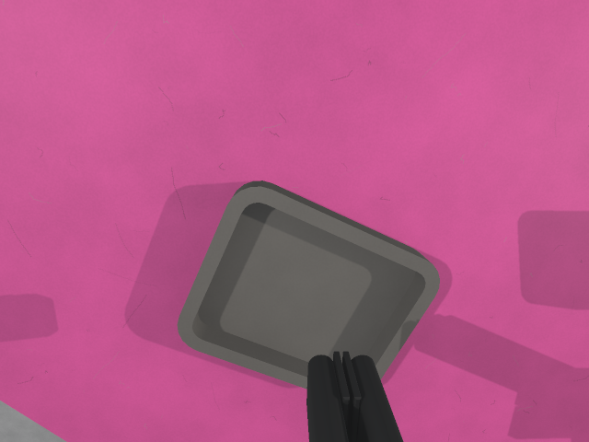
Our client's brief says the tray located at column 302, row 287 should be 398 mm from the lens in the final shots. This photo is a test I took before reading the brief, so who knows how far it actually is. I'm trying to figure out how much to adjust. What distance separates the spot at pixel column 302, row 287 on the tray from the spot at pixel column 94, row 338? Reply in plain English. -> Around 101 mm, point to point.
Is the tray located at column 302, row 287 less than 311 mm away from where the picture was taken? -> yes
